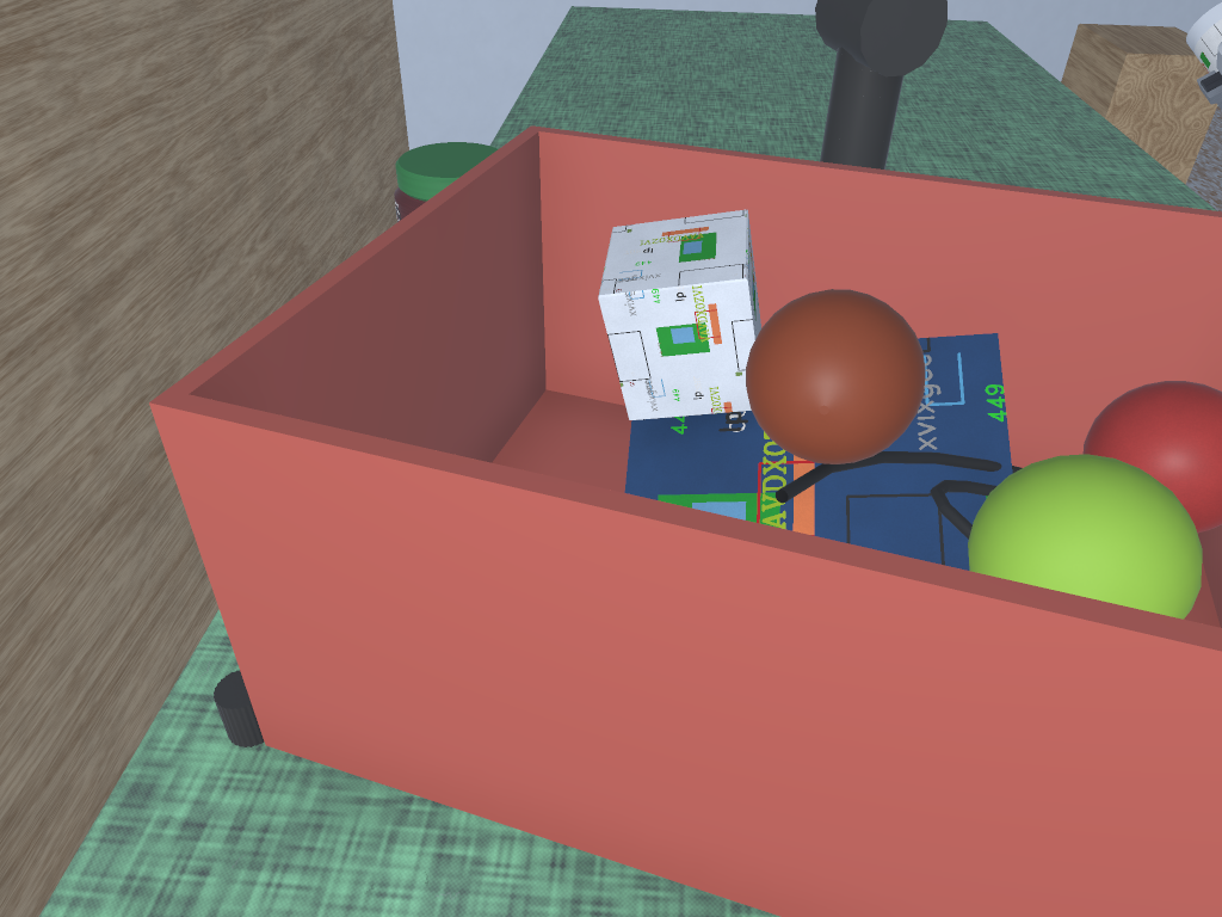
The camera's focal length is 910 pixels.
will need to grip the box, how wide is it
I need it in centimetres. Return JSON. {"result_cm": 7}
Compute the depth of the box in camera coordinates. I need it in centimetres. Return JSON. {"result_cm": 40.8}
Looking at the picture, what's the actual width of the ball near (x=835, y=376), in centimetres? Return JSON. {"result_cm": 6.3}
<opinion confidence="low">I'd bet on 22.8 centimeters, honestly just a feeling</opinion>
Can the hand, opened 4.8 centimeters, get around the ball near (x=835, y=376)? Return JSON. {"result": false}
